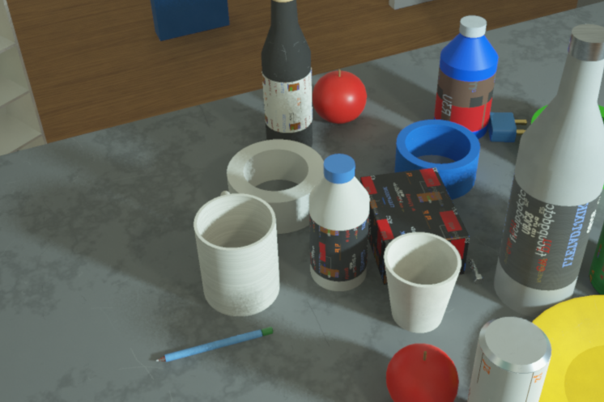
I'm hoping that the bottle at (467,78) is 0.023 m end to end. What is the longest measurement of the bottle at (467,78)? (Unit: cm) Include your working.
Depth ≈ 95.4 cm
Endpoints: (459, 123), (475, 16)
Apparent size = sqrt((475 - 459)^2 + (123 - 16)^2) = 108 px
Focal length ≈ 780 px
True size = depth * apparent size / focal length = 95.4 * 108 / 780 = 13.2 cm
